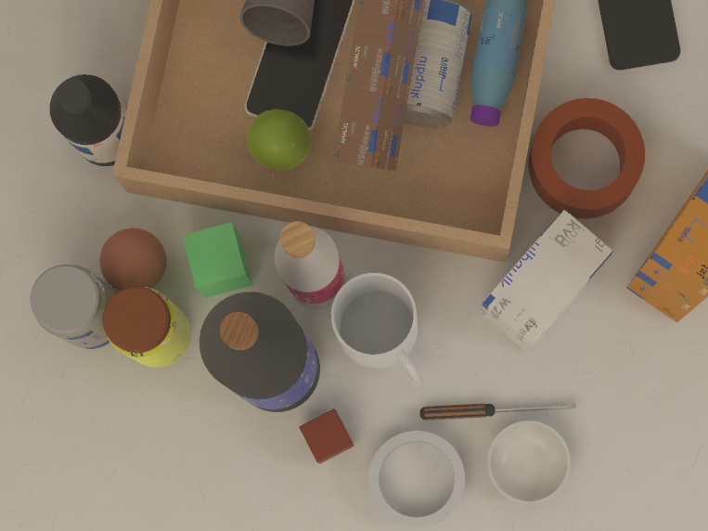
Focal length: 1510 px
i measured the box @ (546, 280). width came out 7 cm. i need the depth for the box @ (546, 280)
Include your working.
Physical size ≈ 7.0 cm (from the question)
Opposite edges: (521, 259), (571, 302)
Apparent size = √((571 - 521)² + (302 - 259)²) = 66 px
Distance from the camera = focal length × physical size / apparent size = 1510 × 7.0 / 66 = 160.2 cm
